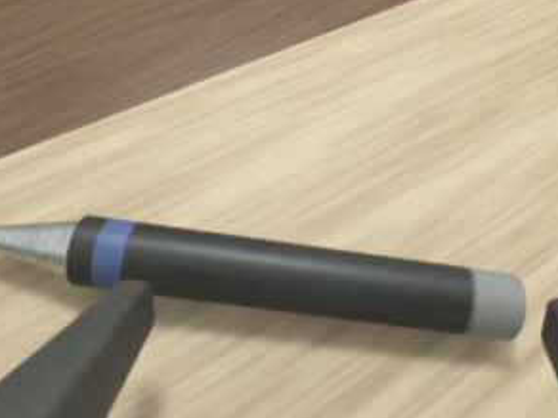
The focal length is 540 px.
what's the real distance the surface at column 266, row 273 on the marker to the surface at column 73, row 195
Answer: 62 mm
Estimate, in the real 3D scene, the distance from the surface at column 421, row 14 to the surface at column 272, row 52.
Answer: 60 mm
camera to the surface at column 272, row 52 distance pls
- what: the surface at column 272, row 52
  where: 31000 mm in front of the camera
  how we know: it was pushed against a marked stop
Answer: It looks closer to 185 mm, so I'd double-check that 31000 mm.
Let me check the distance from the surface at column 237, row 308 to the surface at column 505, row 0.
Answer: 159 mm
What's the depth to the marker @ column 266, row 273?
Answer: 129 mm
